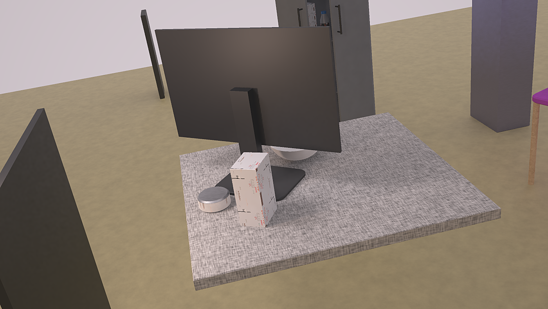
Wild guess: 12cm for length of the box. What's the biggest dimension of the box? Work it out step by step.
Depth ≈ 133.1 cm
Edge pixels: (247, 152), (259, 226)
Size in the image = √((259 − 247)² + (226 − 152)²) = 75 px
Focal length ≈ 550 px
True size = depth × size in the image ÷ focal length = 133.1 × 75 ÷ 550 = 18.1 cm
